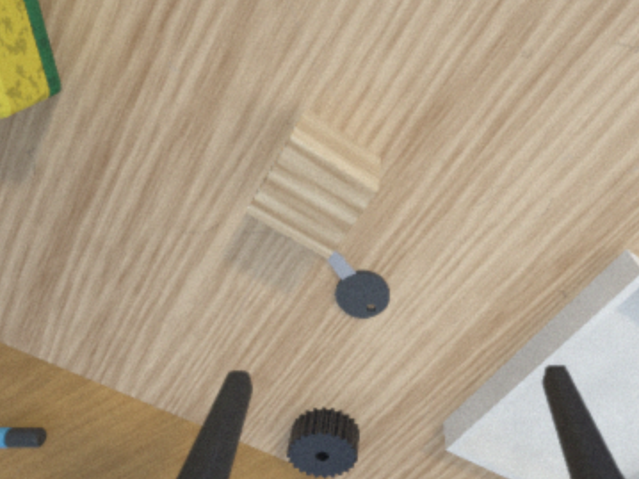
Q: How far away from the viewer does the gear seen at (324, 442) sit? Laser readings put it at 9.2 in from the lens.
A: It's 9.2 in.
